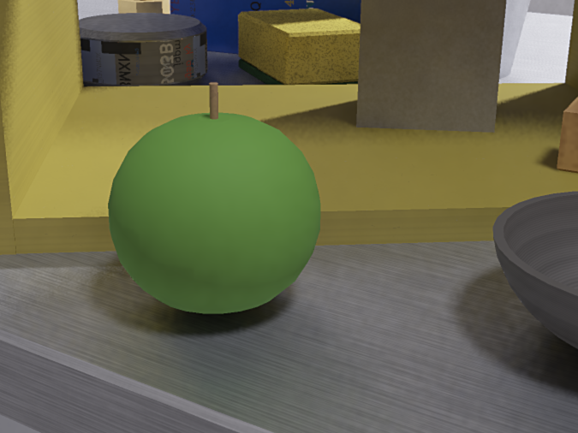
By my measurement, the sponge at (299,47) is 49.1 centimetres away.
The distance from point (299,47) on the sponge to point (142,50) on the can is 8.7 centimetres.
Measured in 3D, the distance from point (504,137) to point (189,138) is 19.3 centimetres.
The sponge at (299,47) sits 49.1 centimetres from the camera.
